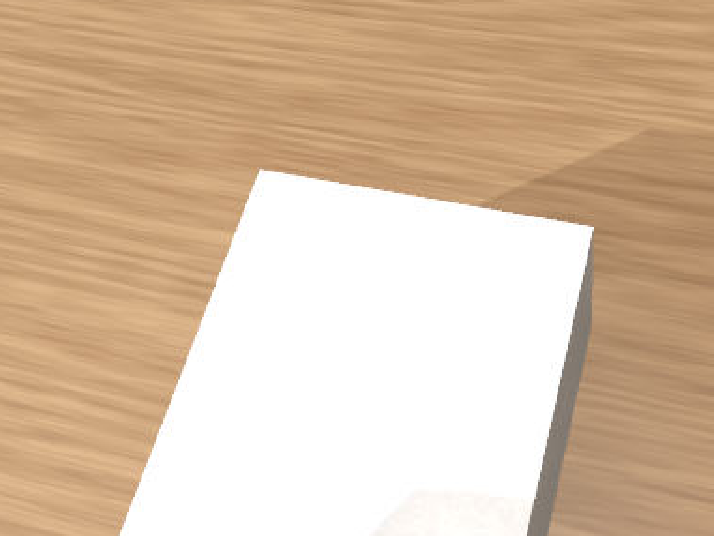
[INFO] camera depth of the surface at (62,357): 0.216 metres
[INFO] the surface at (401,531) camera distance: 0.138 metres
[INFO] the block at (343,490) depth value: 0.142 metres
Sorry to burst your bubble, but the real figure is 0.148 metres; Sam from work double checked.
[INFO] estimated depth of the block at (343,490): 0.148 metres
